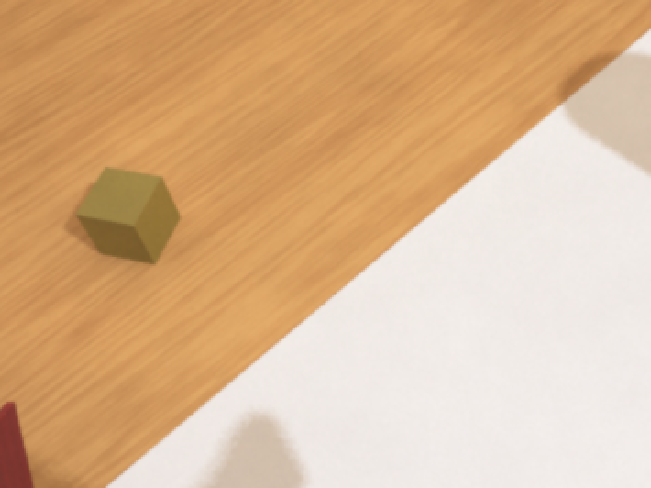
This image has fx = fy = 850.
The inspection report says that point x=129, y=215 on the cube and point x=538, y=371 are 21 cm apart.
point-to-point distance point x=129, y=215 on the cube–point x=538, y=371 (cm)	21
